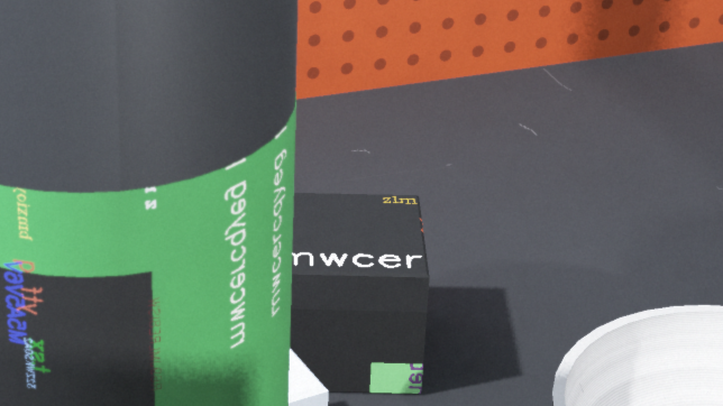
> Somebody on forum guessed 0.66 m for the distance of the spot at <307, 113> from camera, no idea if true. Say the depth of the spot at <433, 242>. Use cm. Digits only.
55.4
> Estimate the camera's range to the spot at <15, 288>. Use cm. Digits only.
28.6
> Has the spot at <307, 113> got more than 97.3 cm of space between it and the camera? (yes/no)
no
